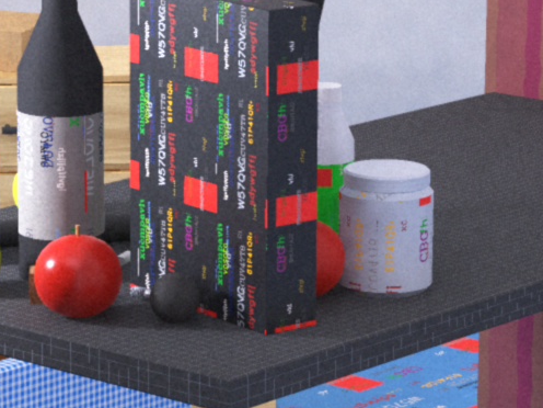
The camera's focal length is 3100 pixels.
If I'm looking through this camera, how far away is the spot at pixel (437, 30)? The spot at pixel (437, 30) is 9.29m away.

9.29m

